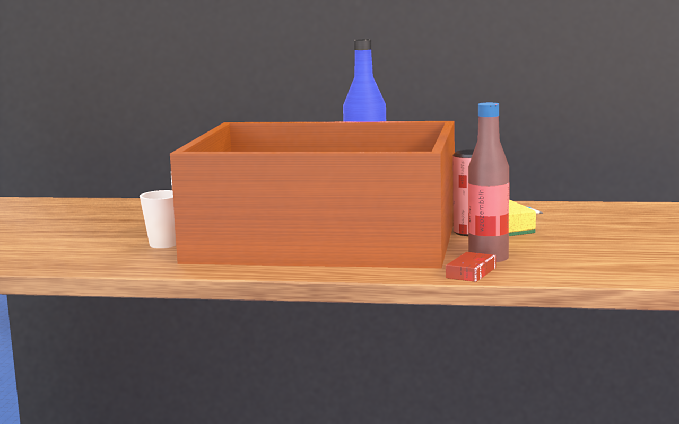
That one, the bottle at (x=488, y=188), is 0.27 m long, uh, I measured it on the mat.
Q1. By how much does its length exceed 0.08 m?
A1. 0.19 m

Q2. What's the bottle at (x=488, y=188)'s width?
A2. About 0.07 m

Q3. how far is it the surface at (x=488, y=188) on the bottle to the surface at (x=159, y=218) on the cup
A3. About 0.64 m

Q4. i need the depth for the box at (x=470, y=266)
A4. About 1.86 m

